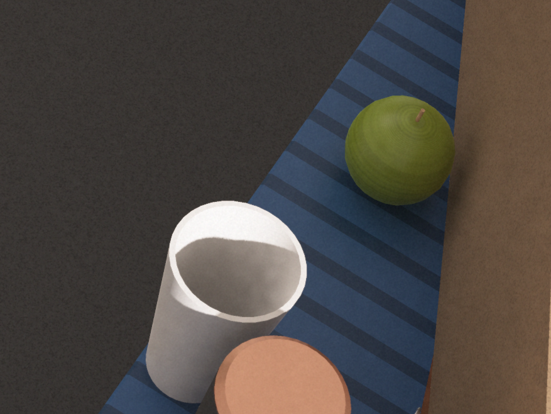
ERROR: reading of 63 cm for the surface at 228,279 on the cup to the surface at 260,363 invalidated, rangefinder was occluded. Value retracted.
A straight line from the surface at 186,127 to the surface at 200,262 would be 126.4 cm long.
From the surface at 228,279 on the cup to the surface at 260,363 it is 11.3 cm.
